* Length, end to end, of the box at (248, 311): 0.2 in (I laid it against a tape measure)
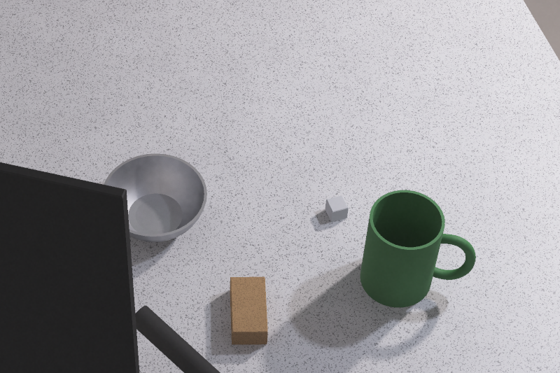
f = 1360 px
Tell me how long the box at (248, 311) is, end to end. It looks closer to 0.2 feet, so I'd double-check that 0.2 in.
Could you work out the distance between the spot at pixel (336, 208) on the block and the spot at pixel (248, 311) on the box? about 0.5 feet
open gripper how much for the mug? about 0.3 feet
